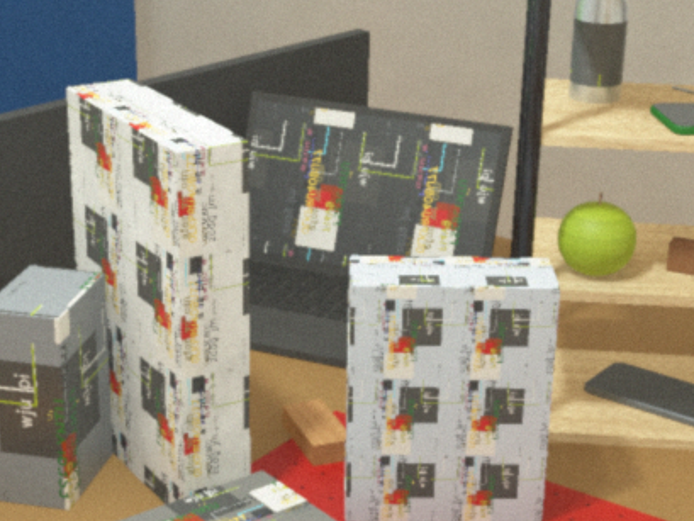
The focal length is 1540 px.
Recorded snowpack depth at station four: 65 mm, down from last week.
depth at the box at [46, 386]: 1199 mm
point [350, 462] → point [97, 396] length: 226 mm
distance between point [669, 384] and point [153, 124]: 568 mm
